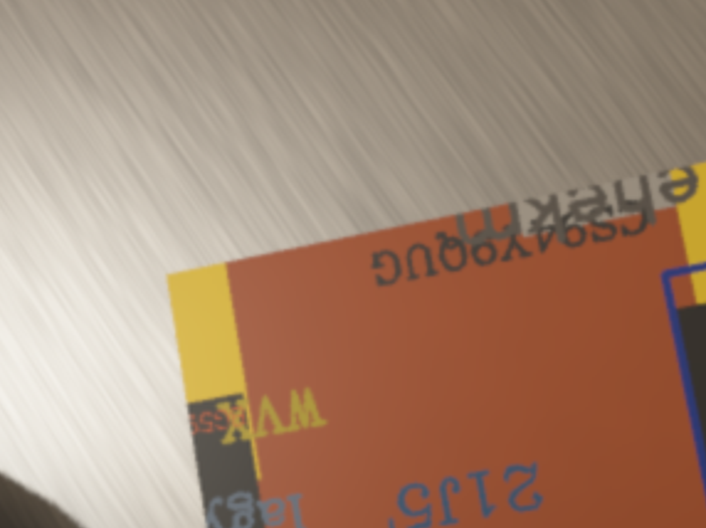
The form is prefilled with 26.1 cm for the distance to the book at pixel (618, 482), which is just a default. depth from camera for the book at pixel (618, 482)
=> Seen from the camera, the book at pixel (618, 482) lies at a depth of 17.7 cm.
